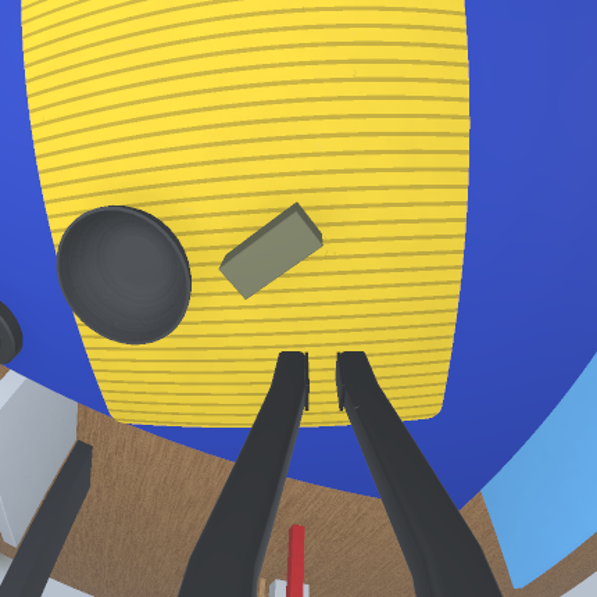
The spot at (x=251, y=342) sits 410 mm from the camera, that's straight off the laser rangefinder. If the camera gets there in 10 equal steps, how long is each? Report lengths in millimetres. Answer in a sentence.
That would be 41 mm.
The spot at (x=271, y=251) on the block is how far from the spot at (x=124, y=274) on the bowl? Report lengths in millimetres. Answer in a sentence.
I get 158 mm.
